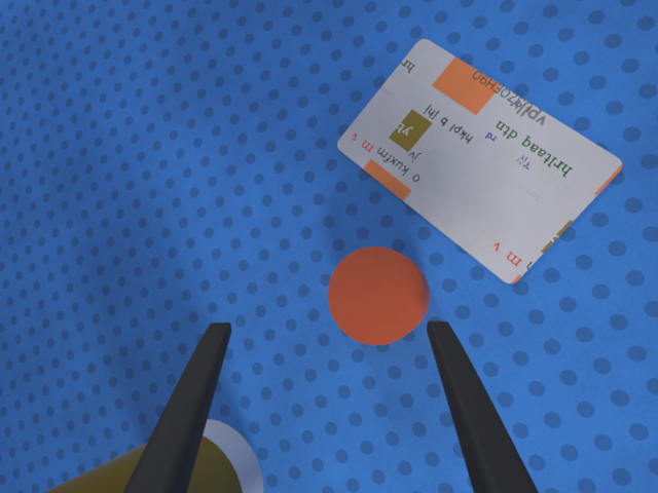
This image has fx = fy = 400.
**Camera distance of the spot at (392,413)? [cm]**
14.8 cm

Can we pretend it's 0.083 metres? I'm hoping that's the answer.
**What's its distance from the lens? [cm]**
14.8 cm

